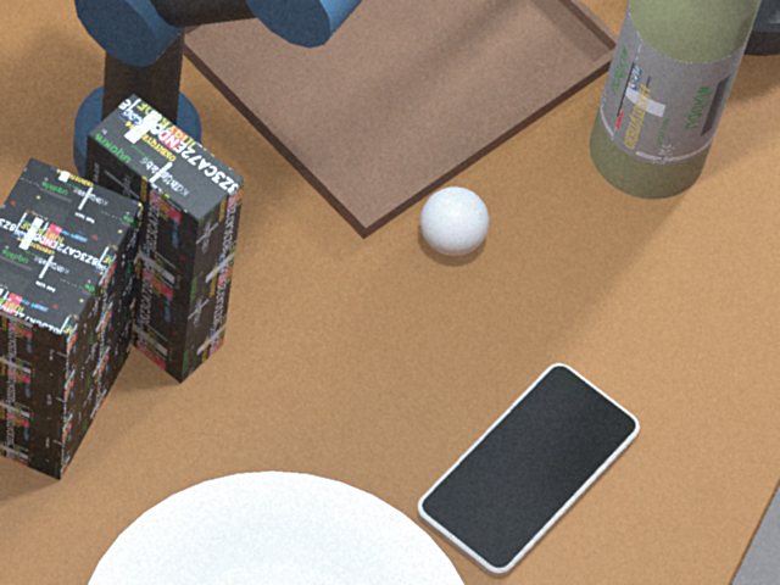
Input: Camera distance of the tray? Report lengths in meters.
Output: Approximately 2.11 m.
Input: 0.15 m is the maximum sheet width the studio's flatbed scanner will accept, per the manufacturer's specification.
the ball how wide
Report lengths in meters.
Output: Approximately 0.04 m.
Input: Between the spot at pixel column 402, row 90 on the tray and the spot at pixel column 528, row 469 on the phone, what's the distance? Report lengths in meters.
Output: Approximately 0.29 m.
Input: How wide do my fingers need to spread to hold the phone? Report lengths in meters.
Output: Approximately 0.07 m.
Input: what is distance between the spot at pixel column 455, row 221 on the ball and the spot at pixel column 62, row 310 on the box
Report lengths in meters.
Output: Approximately 0.31 m.
